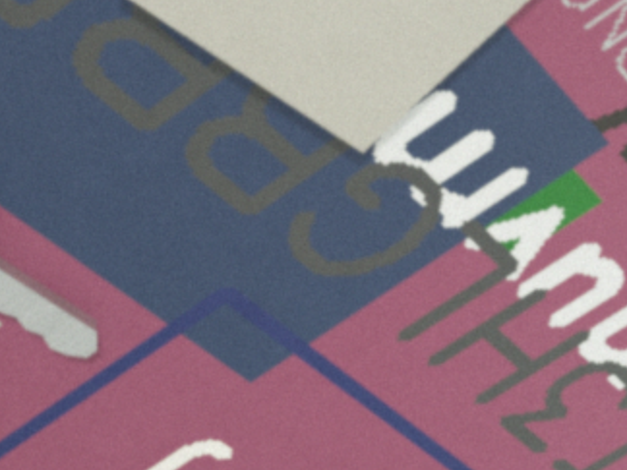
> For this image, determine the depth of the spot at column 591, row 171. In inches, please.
Maybe 8.7 inches.
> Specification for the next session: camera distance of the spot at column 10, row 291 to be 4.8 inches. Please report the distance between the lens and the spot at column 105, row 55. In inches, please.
It's roughly 7.6 inches from the lens.
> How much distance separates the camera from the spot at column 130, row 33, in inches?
It's roughly 7.6 inches from the lens.
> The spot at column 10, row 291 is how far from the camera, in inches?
Close to 8.5 inches.
